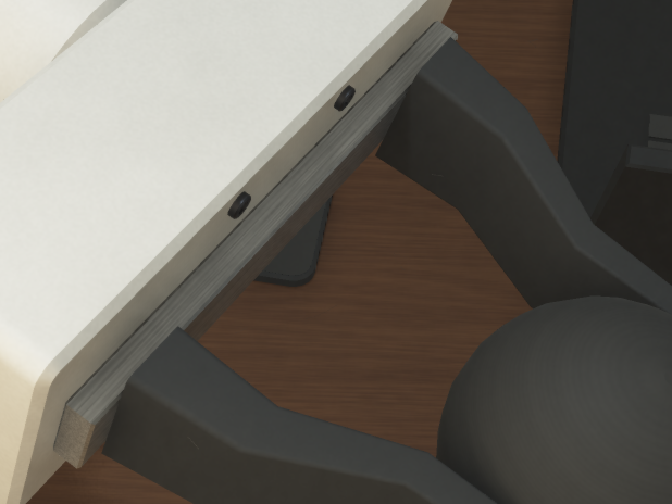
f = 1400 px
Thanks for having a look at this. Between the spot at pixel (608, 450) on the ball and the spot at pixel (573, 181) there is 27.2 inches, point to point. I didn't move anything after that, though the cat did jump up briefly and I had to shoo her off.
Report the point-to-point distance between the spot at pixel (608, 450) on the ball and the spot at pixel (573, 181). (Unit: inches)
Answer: 27.2 inches
